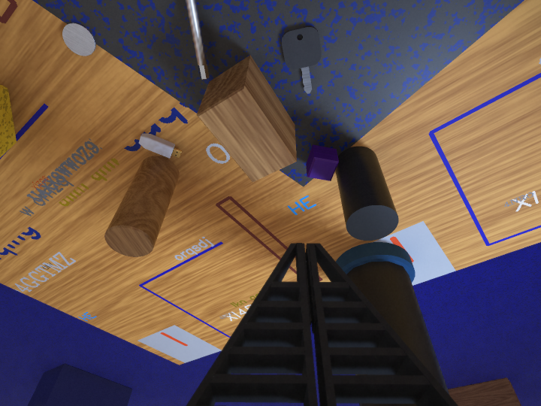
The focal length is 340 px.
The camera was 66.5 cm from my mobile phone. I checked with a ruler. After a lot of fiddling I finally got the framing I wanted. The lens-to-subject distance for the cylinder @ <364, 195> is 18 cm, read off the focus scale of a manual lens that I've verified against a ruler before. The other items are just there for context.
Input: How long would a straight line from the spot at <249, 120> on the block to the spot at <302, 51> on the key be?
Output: 4.9 cm.
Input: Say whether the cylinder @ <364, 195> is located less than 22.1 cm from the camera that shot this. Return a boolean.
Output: True
